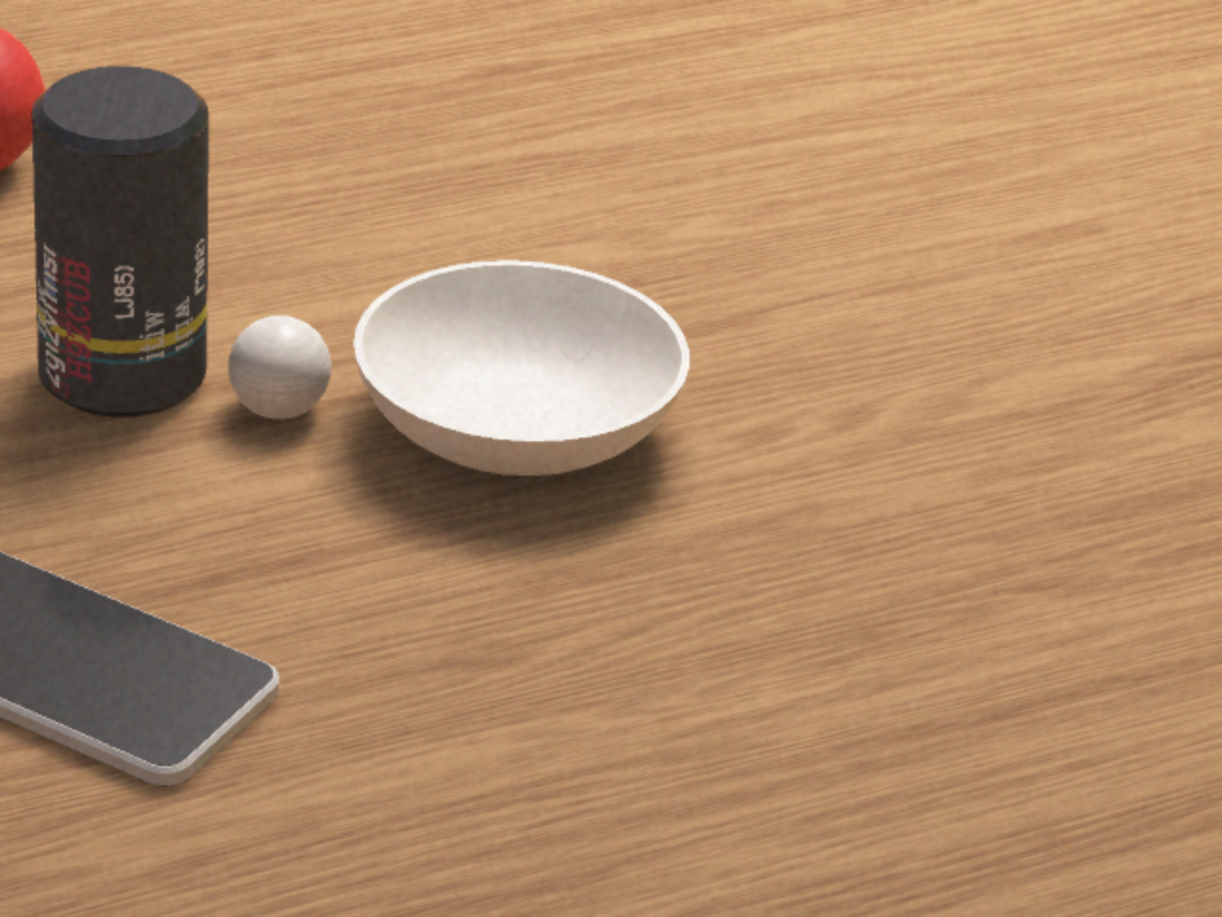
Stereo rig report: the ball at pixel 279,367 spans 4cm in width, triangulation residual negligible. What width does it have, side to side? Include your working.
Actual size = 4.0 cm (from the question)
No estimate is needed, so the answer is 4.0 cm.
